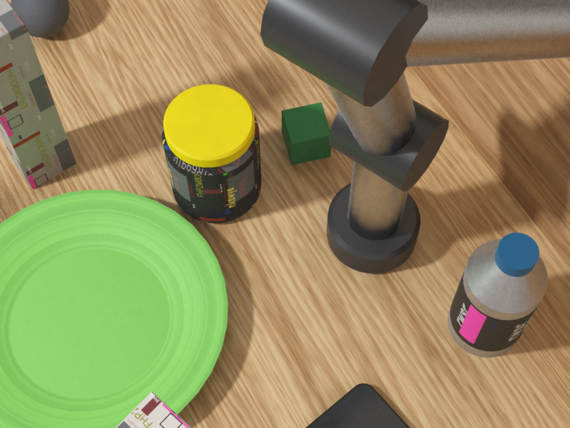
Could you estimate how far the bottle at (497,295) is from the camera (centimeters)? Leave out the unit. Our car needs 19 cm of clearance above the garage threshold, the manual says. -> 72.7
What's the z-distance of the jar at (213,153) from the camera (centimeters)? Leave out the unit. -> 78.3
